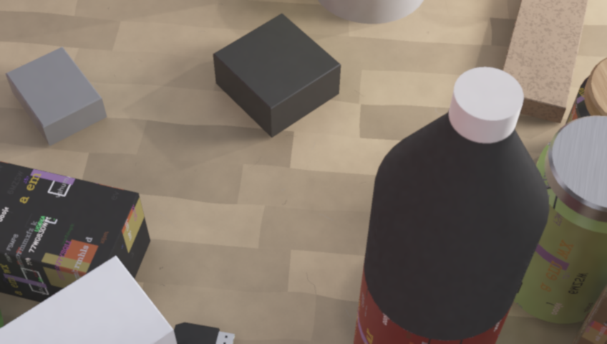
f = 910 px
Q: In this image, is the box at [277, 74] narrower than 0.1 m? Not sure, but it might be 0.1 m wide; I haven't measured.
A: Yes.
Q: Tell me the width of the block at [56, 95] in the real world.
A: Looks like 0.06 m.
